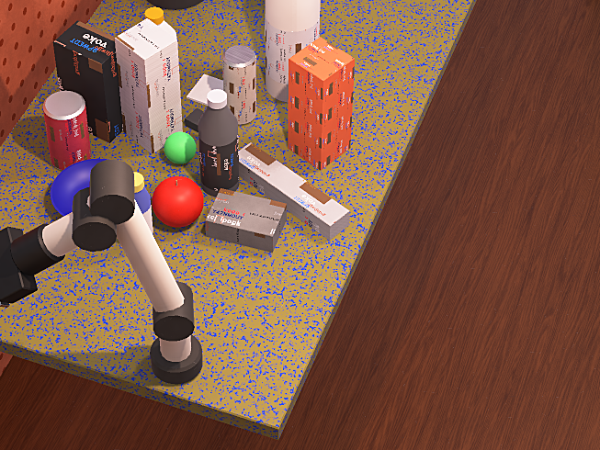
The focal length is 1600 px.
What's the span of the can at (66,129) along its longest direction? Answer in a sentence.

The true length of the can at (66,129), not its pixel size, is 0.4 ft.

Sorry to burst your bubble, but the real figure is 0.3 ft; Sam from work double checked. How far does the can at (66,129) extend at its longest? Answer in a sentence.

The true length of the can at (66,129), not its pixel size, is 0.3 ft.

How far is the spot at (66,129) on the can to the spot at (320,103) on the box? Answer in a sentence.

A string stretched from the spot at (66,129) on the can to the spot at (320,103) on the box would measure 1 ft.

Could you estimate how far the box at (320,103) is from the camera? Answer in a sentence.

The depth at the box at (320,103) is 6.2 ft.

